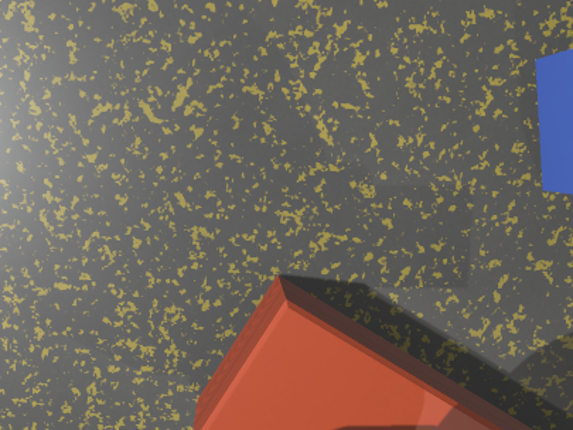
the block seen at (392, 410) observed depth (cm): 11.8
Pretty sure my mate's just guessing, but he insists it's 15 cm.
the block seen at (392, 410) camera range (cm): 11.8
